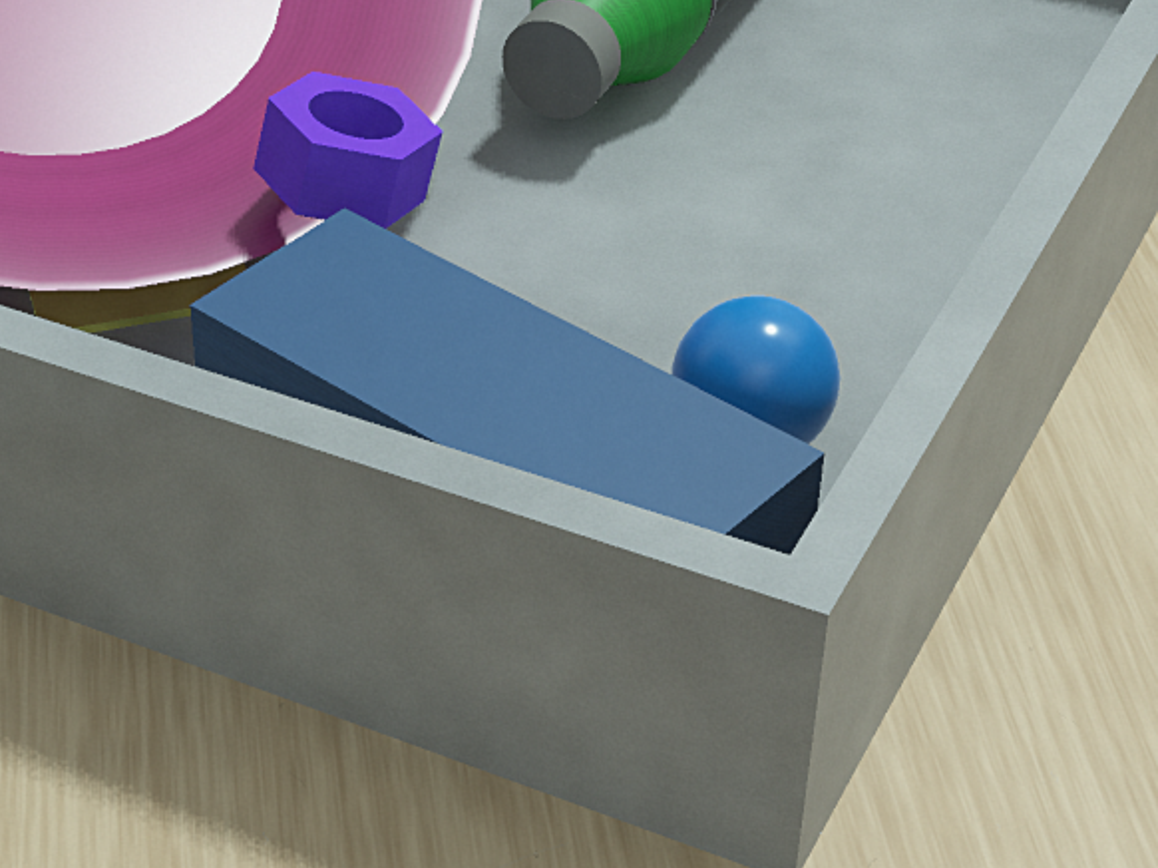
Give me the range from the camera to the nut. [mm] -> 653
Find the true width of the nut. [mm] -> 43
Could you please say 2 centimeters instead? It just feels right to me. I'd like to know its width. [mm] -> 43
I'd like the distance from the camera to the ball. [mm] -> 619
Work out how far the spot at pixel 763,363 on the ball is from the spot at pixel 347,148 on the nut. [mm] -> 116
